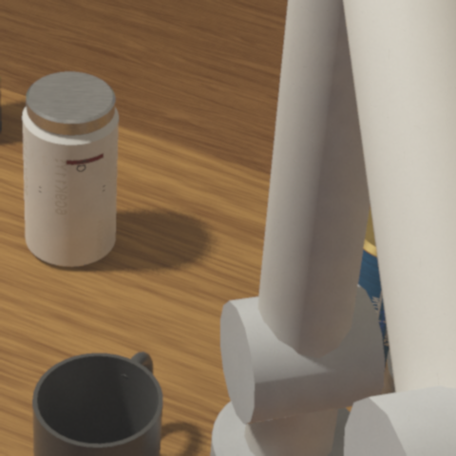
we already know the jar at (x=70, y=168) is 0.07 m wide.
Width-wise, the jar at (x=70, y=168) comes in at 0.07 m.
